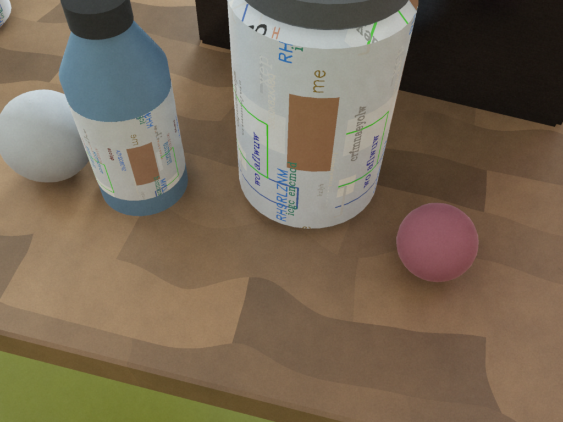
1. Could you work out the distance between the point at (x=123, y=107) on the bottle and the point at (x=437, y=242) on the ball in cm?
My estimate is 17 centimetres.
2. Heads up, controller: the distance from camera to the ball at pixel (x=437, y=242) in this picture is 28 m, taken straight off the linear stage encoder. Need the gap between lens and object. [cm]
That 28 m doesn't fit this picture. I'd estimate 28 centimetres.
